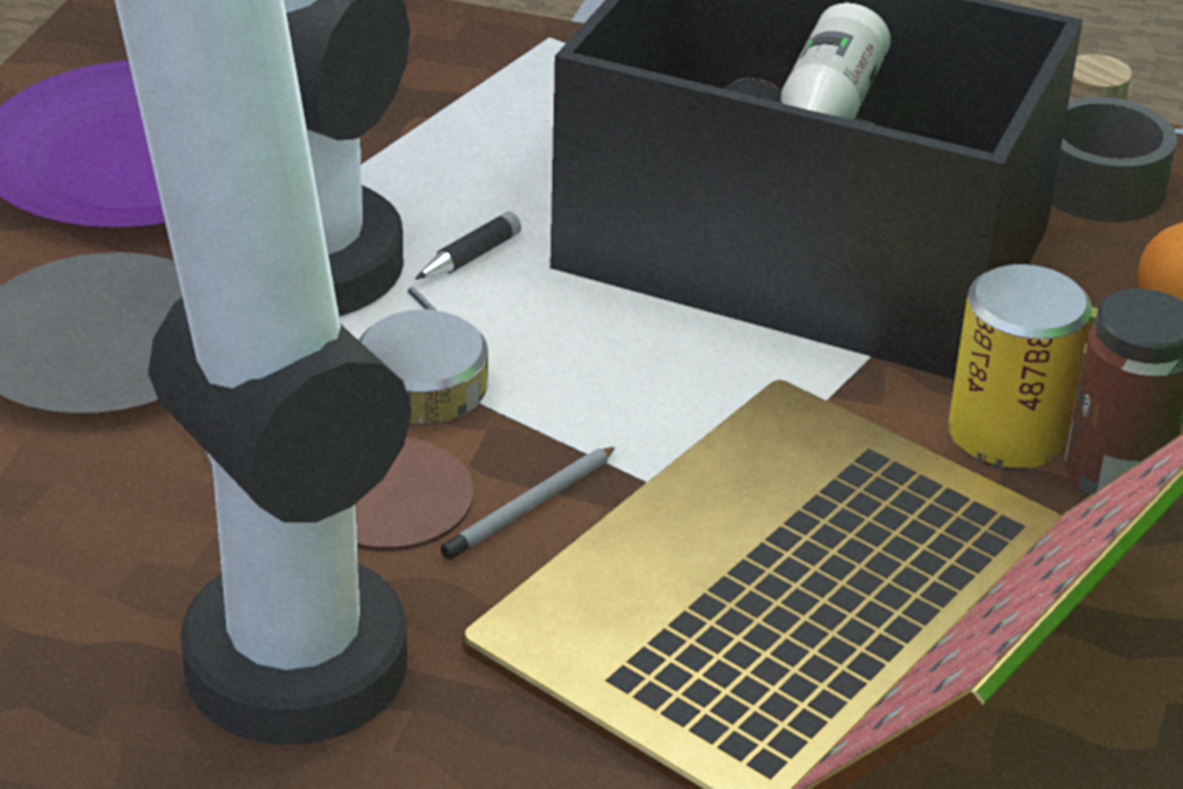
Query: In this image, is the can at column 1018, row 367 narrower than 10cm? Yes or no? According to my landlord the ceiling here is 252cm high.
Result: yes
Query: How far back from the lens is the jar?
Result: 137cm
